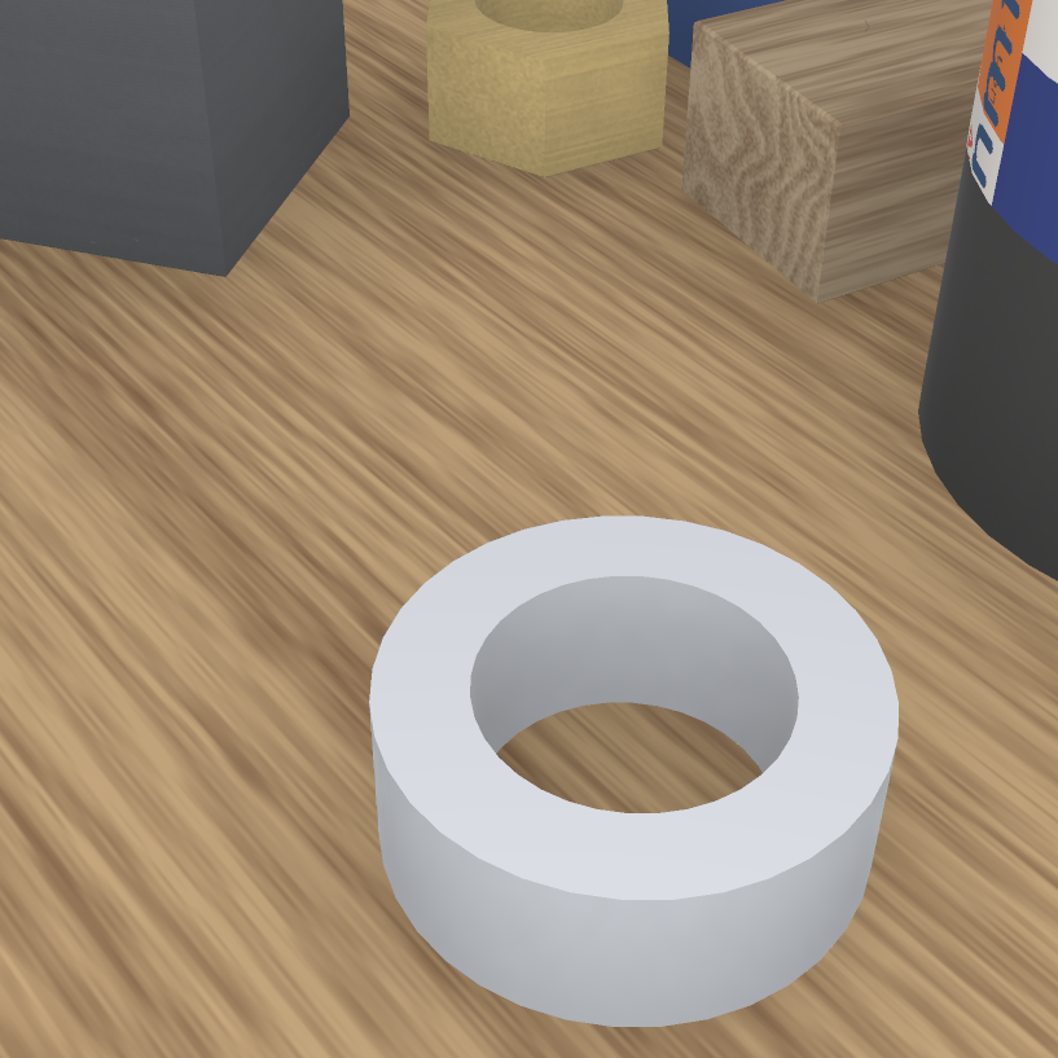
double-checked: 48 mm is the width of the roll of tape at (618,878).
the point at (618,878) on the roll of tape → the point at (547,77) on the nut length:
155 mm.
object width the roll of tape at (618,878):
48 mm.
